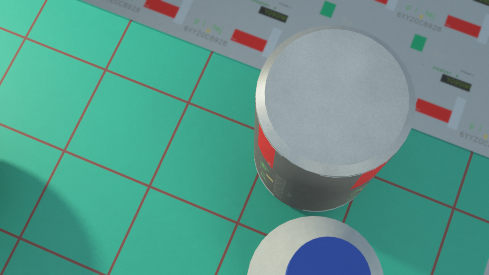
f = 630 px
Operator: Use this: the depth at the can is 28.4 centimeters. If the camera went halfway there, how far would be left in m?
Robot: 0.142 m
